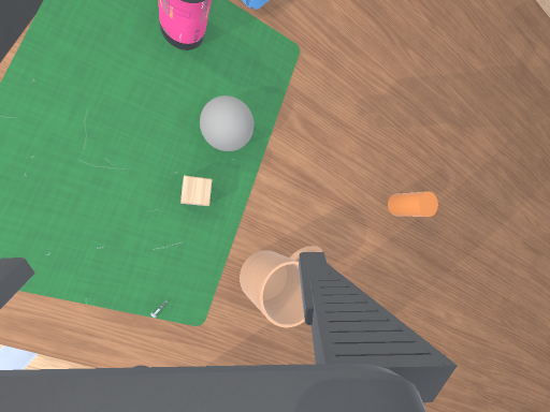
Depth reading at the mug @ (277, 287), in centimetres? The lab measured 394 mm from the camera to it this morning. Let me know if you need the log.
39.4 centimetres

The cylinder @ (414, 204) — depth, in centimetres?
42.4 centimetres

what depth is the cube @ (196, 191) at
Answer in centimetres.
32.7 centimetres

